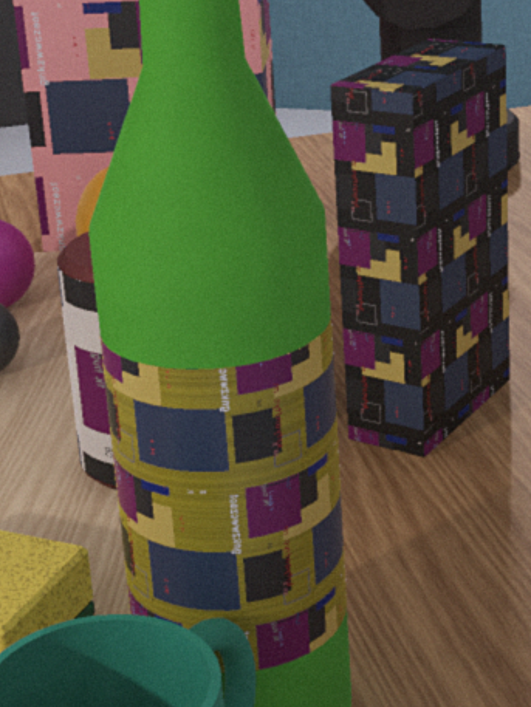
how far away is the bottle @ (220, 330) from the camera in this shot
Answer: Relative to the camera, the bottle @ (220, 330) sits at a depth of 46.4 centimetres.
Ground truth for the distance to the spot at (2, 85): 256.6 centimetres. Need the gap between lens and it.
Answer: Relative to the camera, the spot at (2, 85) sits at a depth of 256.6 centimetres.
